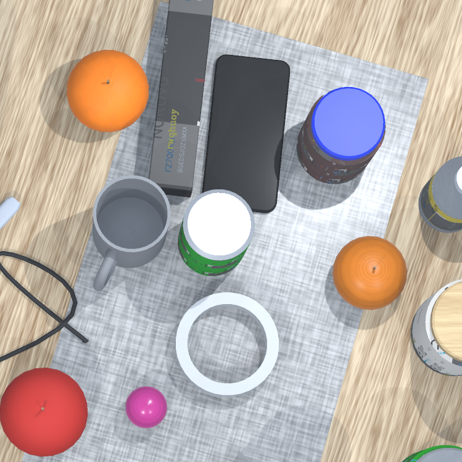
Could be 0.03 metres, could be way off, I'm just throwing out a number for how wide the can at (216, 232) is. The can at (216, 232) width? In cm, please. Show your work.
Depth ≈ 209.6 cm
Opposite edges: (182, 219), (248, 245)
Span in pixels = sqrt((248 - 182)^2 + (245 - 219)^2) = 71 px
Focal length ≈ 2290 px
Physical span = depth * span in pixels / focal length = 209.6 * 71 / 2290 = 6.5 cm
